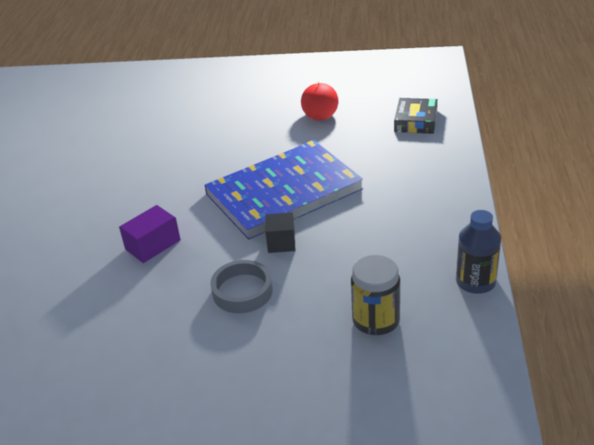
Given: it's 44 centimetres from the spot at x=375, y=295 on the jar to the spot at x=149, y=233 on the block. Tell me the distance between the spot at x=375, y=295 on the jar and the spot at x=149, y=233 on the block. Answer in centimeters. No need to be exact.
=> 44
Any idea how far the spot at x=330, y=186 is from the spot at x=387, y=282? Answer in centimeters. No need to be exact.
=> 38
